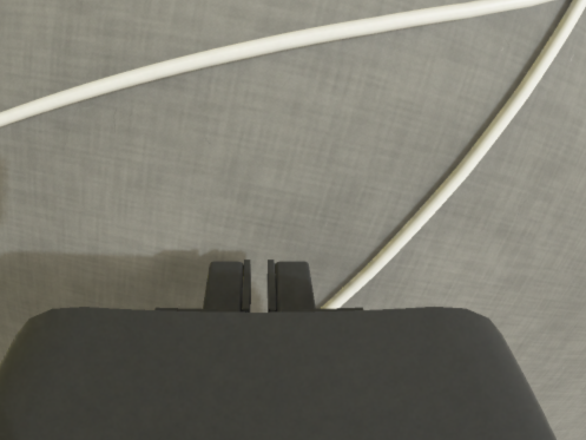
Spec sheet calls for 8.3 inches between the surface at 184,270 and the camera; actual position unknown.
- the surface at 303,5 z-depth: 4.7 inches
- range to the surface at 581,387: 9.2 inches
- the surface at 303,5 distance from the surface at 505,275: 5.4 inches
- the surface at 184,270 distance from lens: 6.5 inches
